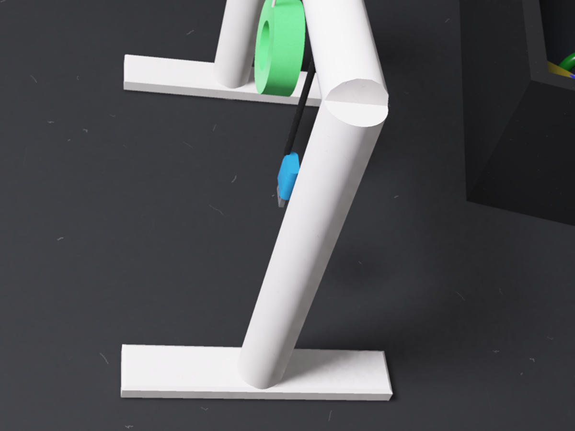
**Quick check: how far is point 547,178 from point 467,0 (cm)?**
23.8

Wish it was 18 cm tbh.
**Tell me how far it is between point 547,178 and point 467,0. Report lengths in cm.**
23.8

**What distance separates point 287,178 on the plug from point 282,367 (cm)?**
10.9

